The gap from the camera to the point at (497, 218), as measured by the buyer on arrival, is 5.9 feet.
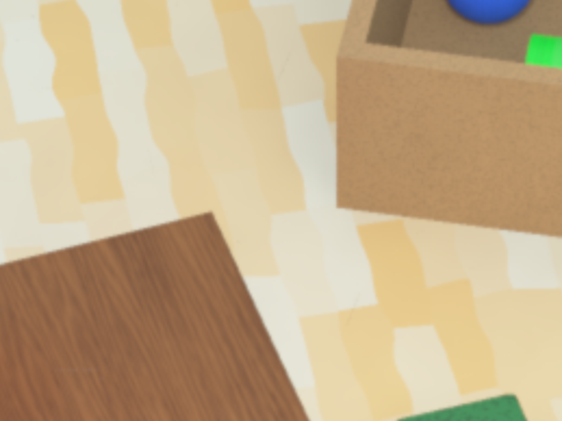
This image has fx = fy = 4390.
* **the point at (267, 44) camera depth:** 6.2 feet
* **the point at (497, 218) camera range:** 5.9 feet
